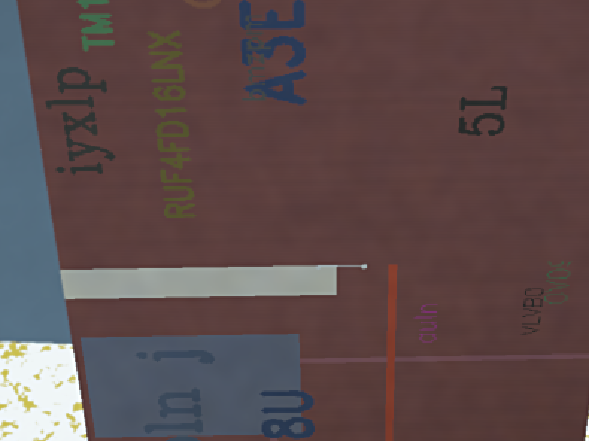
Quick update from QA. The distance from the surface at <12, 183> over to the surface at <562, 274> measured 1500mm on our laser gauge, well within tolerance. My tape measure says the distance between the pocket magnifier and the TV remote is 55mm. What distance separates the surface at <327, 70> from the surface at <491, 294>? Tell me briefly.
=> 47mm
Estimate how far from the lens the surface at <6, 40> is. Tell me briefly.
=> Depth: 1866mm.
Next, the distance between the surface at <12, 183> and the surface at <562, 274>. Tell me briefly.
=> It comes to 1500mm.
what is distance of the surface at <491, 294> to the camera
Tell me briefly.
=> The depth is 287mm.
